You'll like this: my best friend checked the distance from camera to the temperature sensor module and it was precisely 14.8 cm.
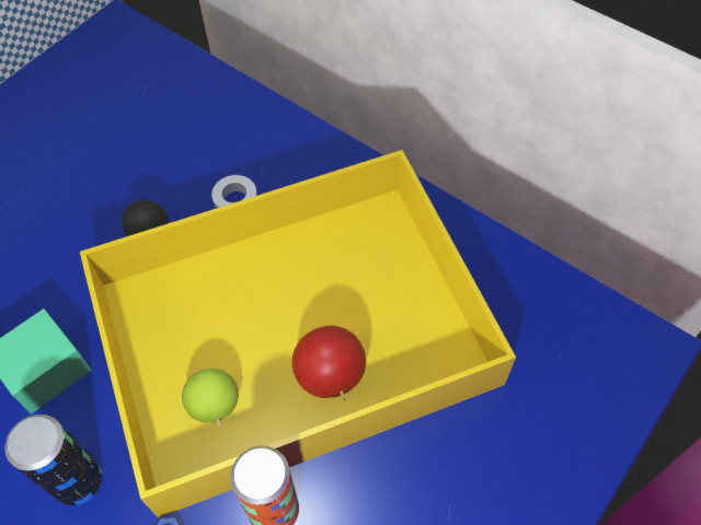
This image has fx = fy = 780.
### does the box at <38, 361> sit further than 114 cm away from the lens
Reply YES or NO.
NO

